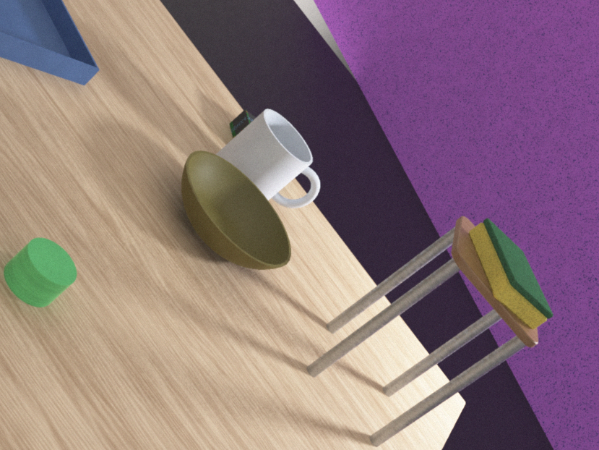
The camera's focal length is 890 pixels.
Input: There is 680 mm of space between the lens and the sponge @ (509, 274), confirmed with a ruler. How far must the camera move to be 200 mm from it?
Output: 480 mm
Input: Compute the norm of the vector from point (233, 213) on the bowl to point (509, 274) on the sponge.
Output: ~262 mm
